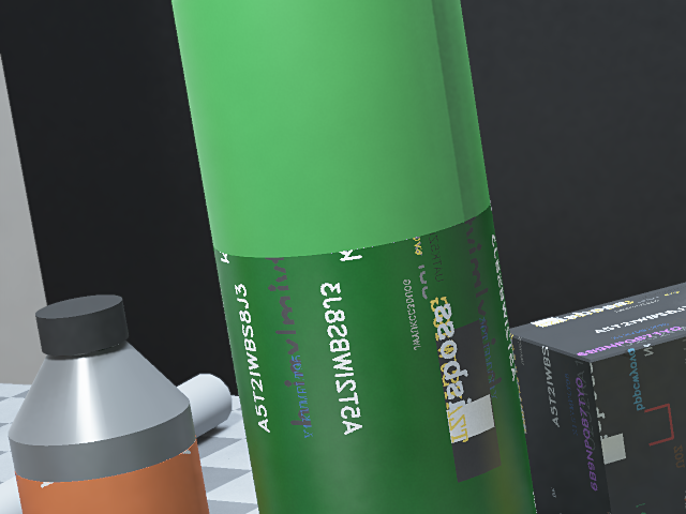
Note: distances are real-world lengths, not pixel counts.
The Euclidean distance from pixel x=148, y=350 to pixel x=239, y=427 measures 47.5 cm.
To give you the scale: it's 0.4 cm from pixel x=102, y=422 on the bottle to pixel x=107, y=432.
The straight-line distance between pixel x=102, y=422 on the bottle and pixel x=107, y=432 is 0.4 cm.
